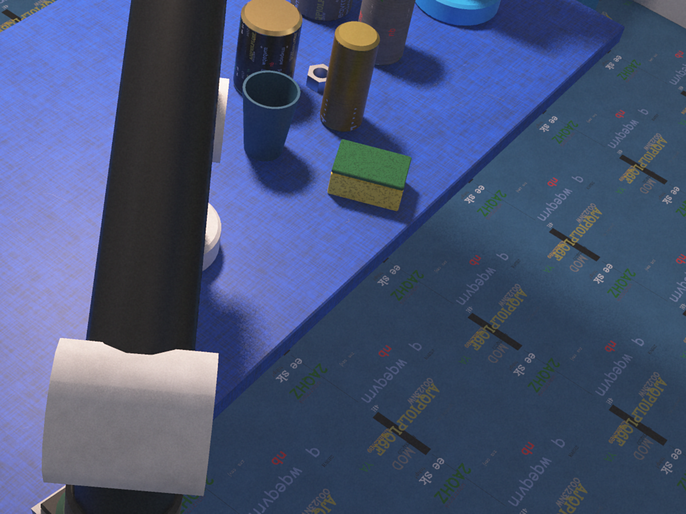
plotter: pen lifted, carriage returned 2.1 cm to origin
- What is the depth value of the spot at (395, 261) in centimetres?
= 266.6
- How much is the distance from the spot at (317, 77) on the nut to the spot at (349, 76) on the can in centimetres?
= 11.3
